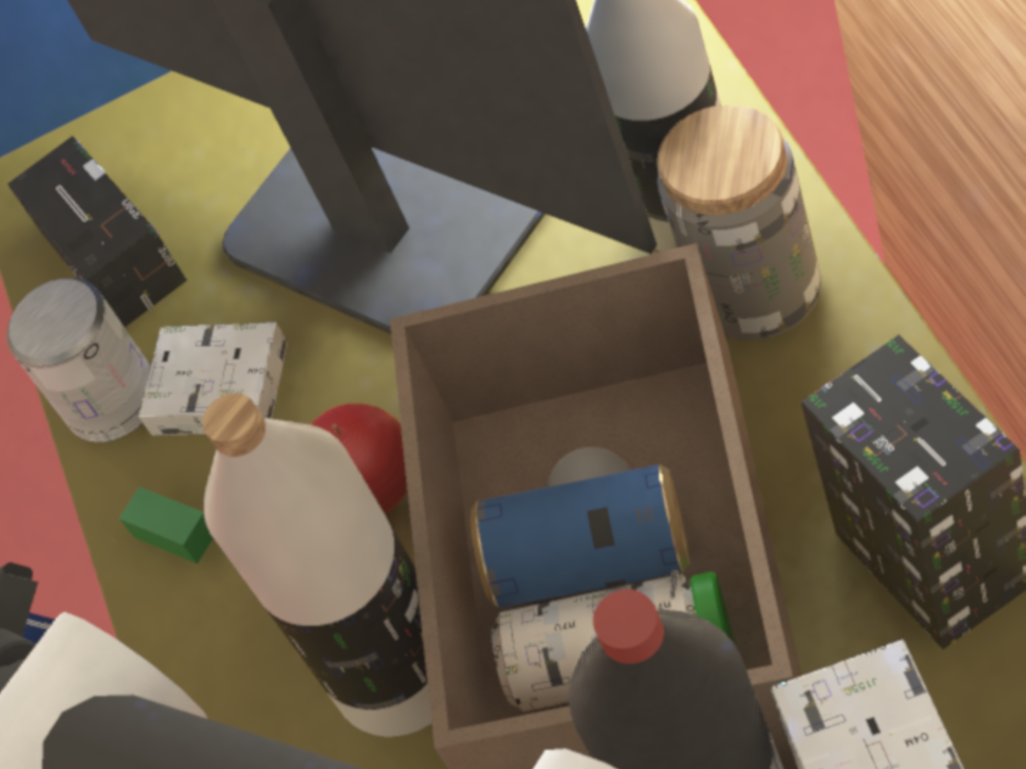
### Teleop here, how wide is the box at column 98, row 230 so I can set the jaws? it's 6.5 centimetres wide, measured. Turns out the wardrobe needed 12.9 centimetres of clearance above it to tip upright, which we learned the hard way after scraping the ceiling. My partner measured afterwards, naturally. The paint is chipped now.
6.5 centimetres

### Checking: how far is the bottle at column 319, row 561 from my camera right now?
116.7 centimetres

